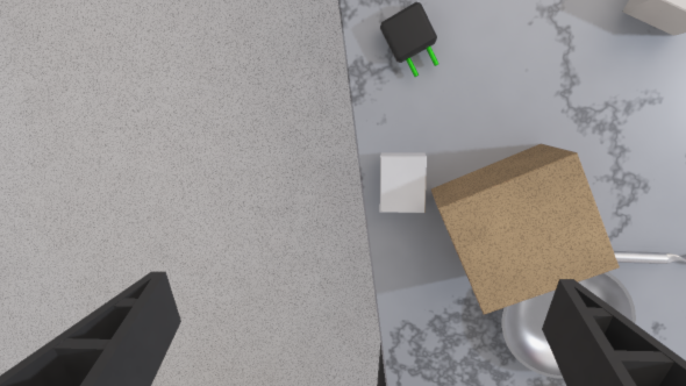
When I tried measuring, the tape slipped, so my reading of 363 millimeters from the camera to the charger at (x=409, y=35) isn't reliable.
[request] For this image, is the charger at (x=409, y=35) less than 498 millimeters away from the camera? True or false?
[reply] true
